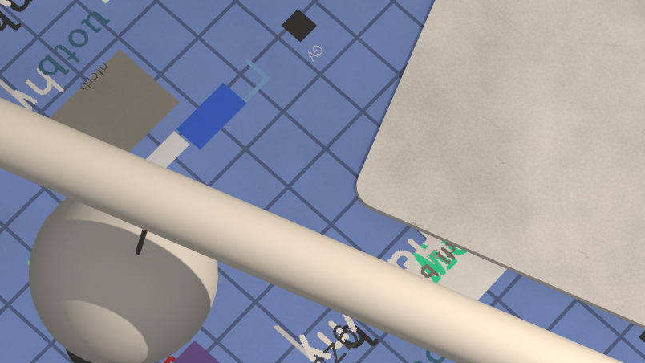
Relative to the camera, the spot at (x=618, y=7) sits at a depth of 1529 millimeters.
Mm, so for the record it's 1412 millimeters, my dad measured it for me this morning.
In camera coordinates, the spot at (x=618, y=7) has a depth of 1412 millimeters.
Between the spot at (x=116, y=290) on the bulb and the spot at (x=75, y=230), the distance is 21 millimeters.
